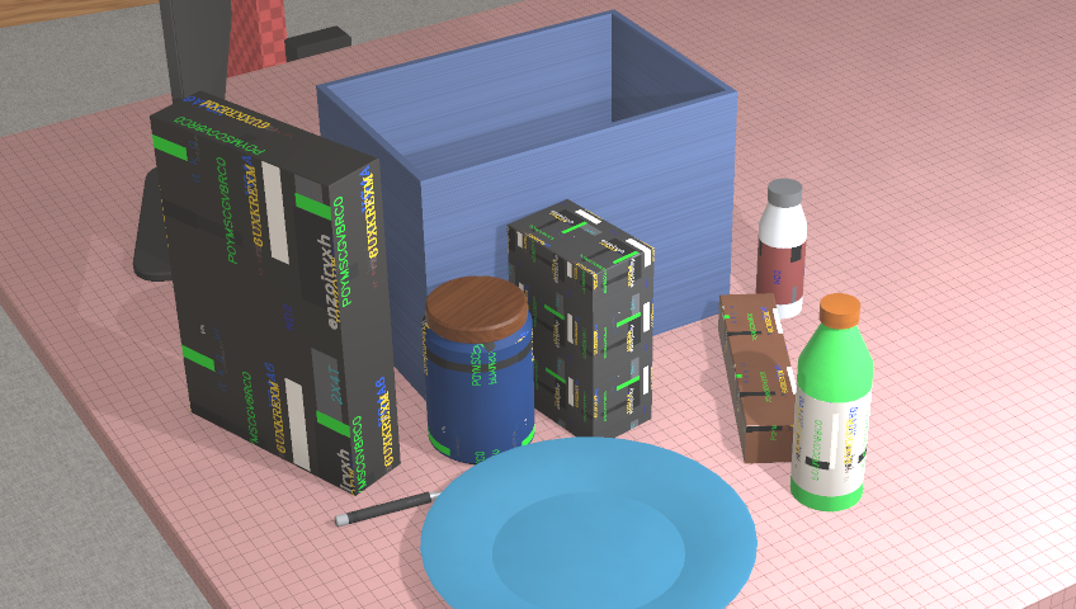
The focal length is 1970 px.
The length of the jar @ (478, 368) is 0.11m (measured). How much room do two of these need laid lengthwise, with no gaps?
0.22m.
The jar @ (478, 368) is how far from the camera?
1.13m.
